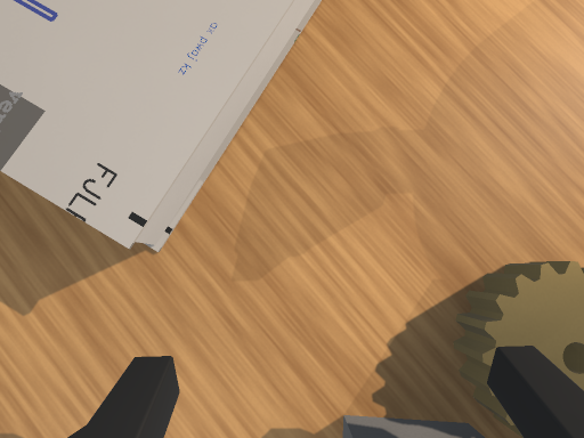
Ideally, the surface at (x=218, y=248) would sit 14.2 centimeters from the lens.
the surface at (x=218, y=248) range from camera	11.2 centimeters
